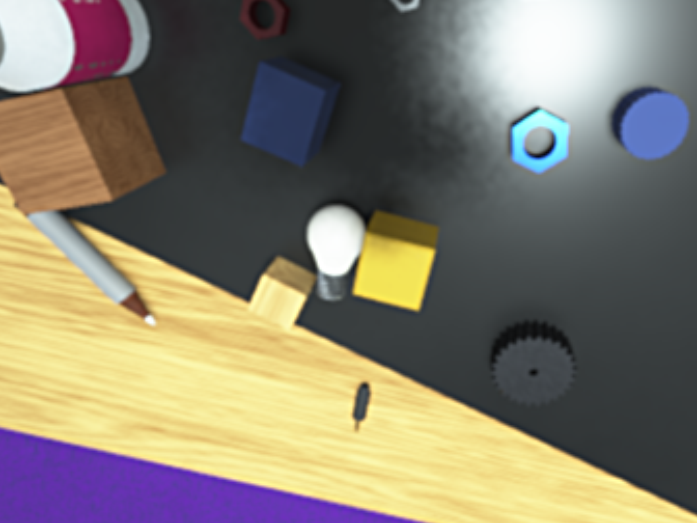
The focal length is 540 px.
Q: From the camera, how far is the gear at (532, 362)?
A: about 0.3 metres
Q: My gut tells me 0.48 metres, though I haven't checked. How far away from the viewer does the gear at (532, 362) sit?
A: about 0.3 metres
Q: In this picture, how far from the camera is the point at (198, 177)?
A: about 0.321 metres
